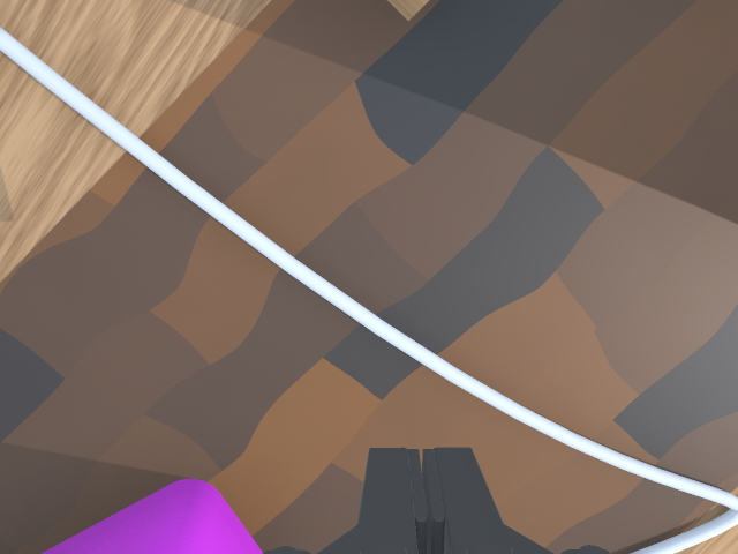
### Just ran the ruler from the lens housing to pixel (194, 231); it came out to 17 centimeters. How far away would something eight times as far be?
136 centimeters

